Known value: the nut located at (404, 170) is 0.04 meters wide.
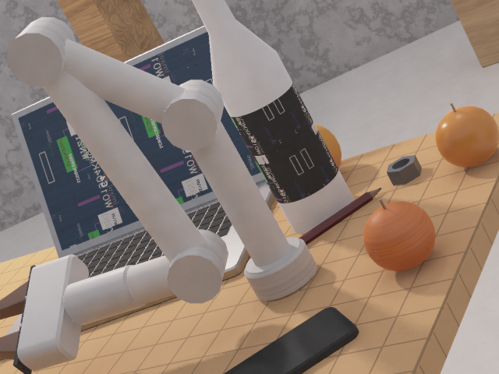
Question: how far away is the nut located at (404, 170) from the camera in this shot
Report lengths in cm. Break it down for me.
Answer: Actual span: about 4.0 cm (from the question)
Opposite edges: (389, 177), (419, 162)
Span in pixels = sqrt((419 - 389)^2 + (177 - 162)^2) = 34 px
Focal length: about 1170 px
Depth = focal length * actual span / span in pixels = 1170 * 4.0 / 34 = 137.6 cm
